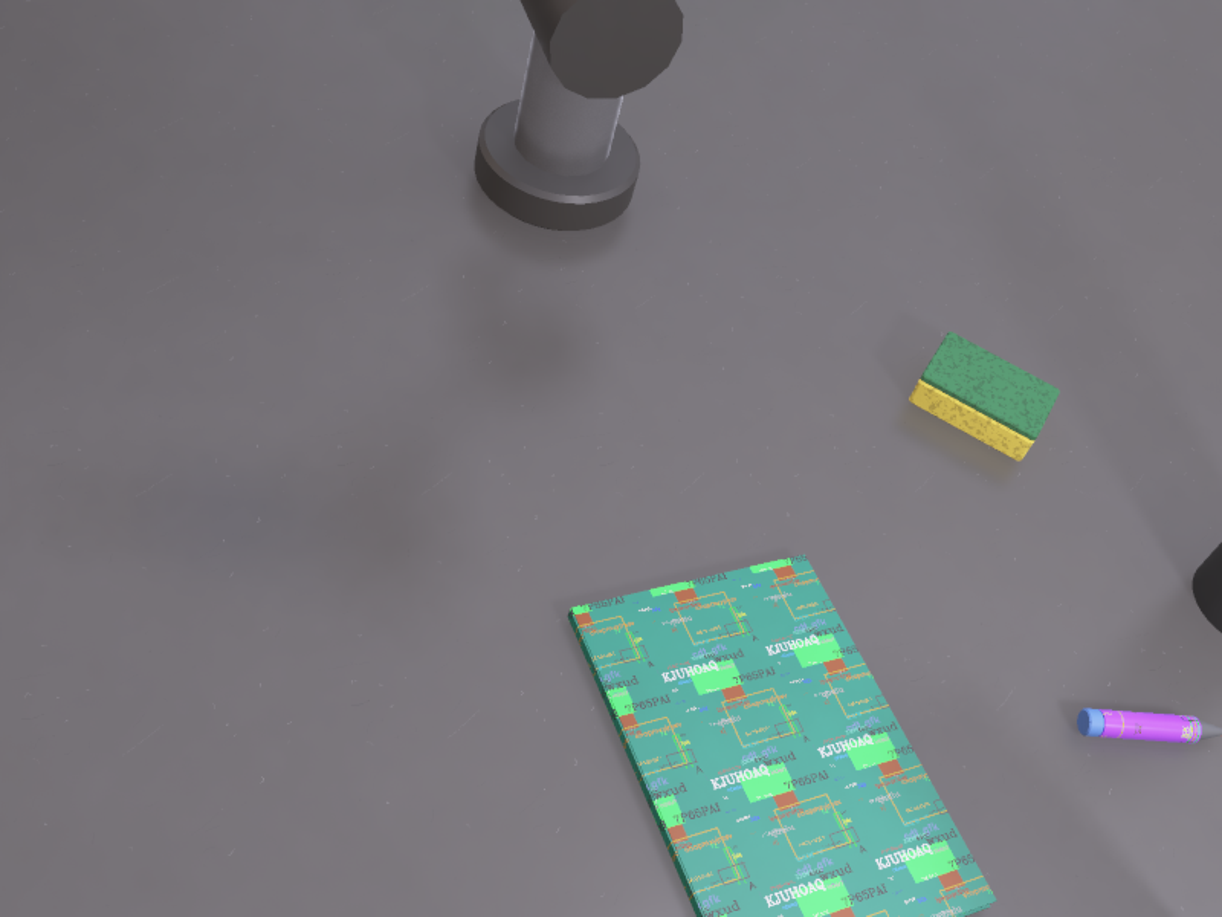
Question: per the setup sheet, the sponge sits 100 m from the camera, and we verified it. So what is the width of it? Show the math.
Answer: 100 m can't be right, so I'll go by the picture.
Distance ~ 101.9 cm
Endpoints: (928, 365), (1041, 426)
Size in pixels = sqrt((1041 - 928)**2 + (426 - 365)**2) = 128 px
Focal length ~ 1410 px
Physical size = distance * size in pixels / focal length = 101.9 * 128 / 1410 = 9.3 cm
